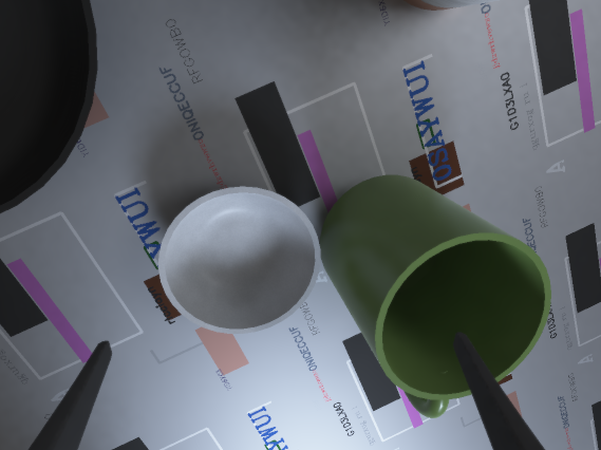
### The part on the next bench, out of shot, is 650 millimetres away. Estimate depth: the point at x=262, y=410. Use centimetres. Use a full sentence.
The z-distance from the camera to the point at x=262, y=410 is 29.9 centimeters.

